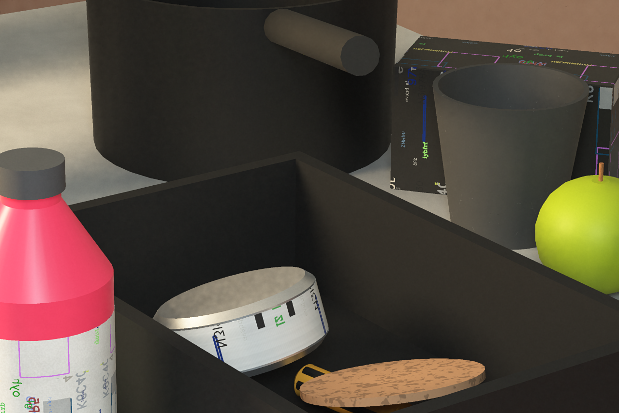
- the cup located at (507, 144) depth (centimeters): 136.7
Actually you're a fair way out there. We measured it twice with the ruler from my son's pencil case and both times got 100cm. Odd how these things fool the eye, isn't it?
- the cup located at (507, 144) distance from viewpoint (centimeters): 100
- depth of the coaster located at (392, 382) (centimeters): 83
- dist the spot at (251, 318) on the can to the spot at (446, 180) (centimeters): 19.8
